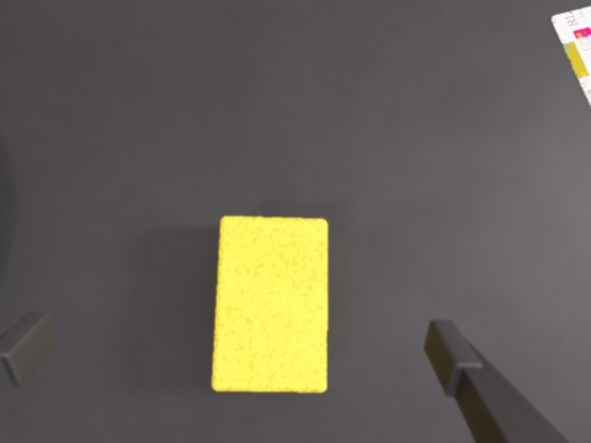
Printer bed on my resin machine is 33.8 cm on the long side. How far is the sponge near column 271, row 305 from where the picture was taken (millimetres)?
Approximately 174 mm.

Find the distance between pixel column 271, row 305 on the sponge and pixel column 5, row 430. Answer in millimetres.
Just about 170 mm.

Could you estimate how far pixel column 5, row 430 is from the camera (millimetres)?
It's about 186 mm away.

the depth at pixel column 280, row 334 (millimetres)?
172 mm or so.

